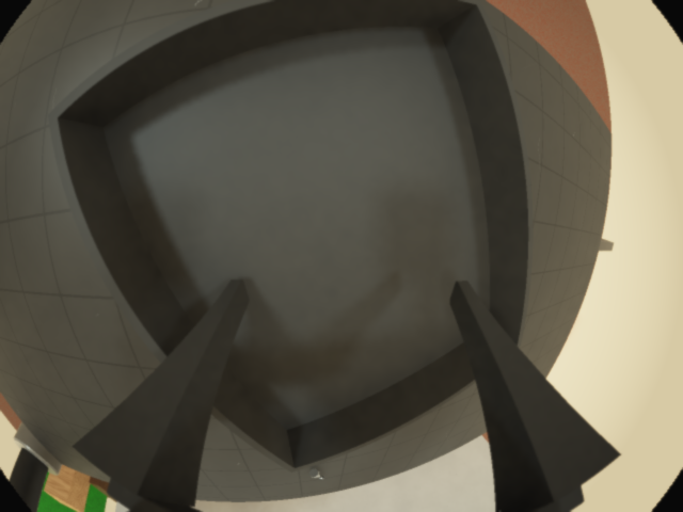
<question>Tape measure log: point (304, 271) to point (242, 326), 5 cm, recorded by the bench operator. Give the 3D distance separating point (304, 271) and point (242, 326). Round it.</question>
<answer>You said it's 5 cm.</answer>
